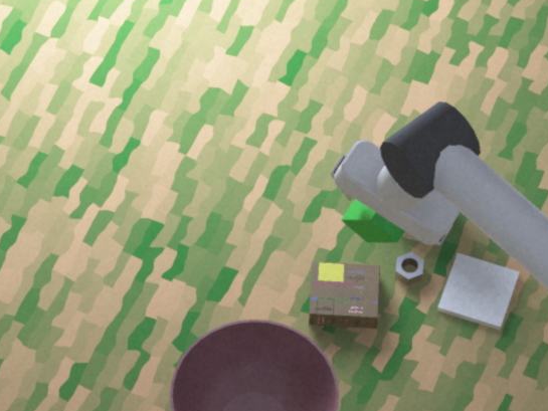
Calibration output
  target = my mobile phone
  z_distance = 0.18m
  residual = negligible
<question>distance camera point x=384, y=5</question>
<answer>3.33m</answer>
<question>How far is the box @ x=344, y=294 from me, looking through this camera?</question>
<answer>3.1m</answer>
